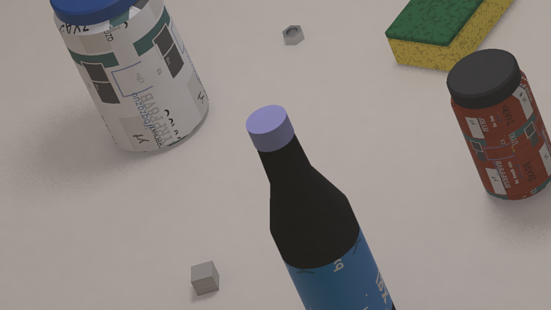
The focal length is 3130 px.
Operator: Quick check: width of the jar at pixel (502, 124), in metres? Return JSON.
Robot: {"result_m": 0.06}
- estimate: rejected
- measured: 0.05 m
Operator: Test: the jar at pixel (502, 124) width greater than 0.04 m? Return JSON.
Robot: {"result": true}
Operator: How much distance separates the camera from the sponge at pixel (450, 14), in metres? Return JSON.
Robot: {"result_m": 2.12}
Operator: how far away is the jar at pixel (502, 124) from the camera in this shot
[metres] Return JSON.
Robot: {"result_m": 1.95}
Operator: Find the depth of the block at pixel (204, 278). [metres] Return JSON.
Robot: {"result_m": 2.01}
